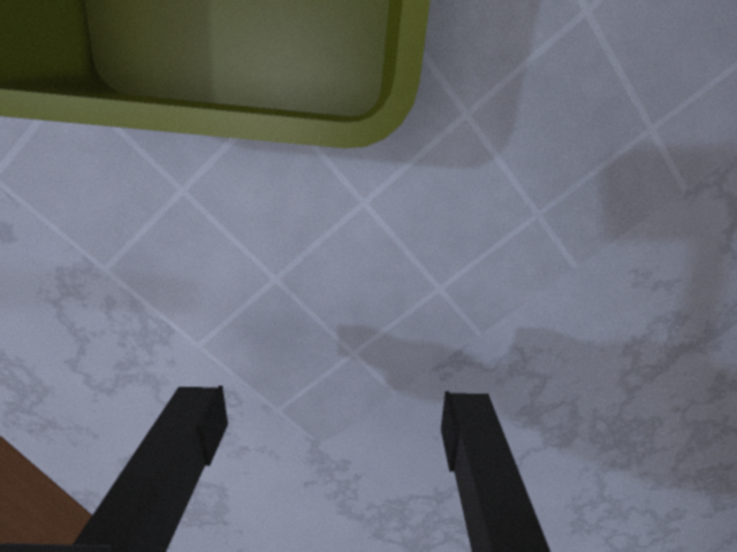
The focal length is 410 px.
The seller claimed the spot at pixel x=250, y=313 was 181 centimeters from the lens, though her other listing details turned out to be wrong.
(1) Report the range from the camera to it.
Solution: 20 centimeters
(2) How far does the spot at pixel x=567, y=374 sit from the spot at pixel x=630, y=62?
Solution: 15 centimeters
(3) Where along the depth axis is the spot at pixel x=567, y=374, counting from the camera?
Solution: 22 centimeters
